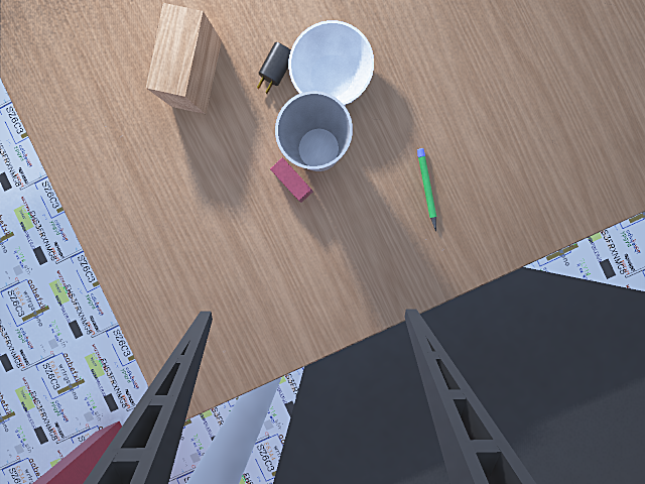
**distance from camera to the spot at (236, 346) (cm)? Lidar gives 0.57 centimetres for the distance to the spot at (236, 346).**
0.57 centimetres can't be right. It looks like about 50.9 centimetres.

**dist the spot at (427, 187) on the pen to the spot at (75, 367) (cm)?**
159 centimetres

